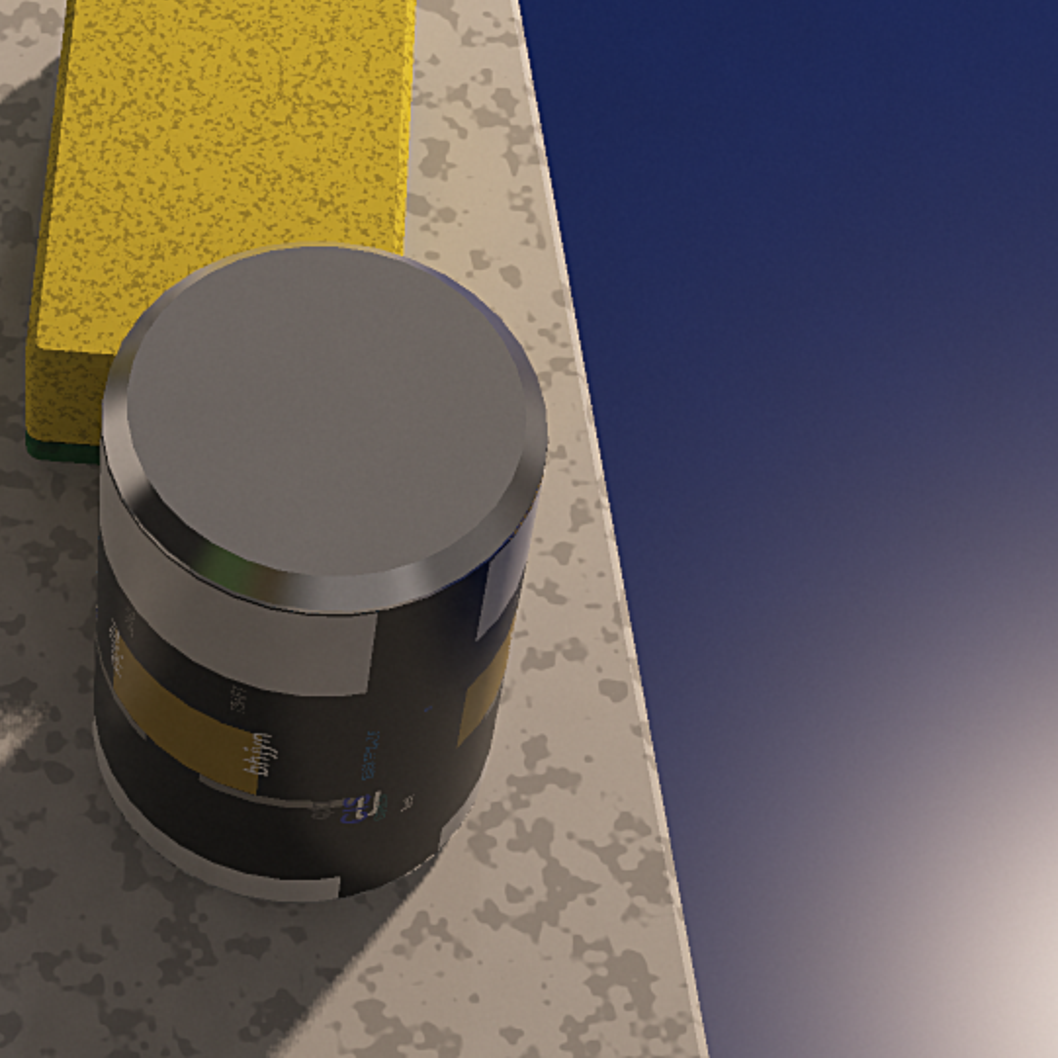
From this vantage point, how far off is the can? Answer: Roughly 631 mm from the viewpoint.
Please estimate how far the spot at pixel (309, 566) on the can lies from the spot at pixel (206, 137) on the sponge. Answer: Approximately 163 mm.
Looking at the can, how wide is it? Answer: I'd put it at 71 mm.
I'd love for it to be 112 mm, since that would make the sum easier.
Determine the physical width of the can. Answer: Somewhere near 71 mm.
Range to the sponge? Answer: Roughly 776 mm.
